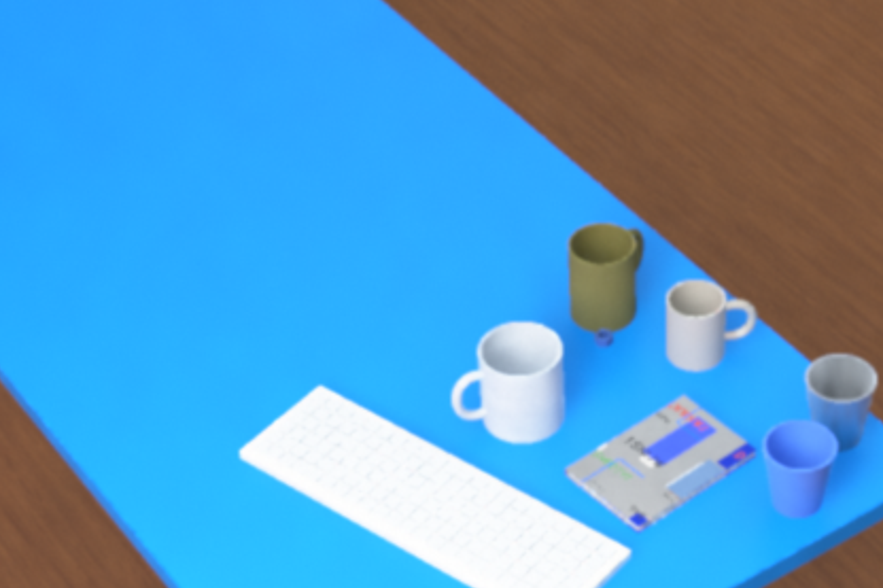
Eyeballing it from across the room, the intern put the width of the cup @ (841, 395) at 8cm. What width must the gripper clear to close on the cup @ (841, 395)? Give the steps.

Depth ≈ 251.1 cm
Opposite edges: (807, 393), (866, 409)
Apparent size = sqrt((866 - 807)^2 + (409 - 393)^2) = 61 px
Focal length ≈ 2340 px
Real size = depth * apparent size / focal length = 251.1 * 61 / 2340 = 6.5 cm
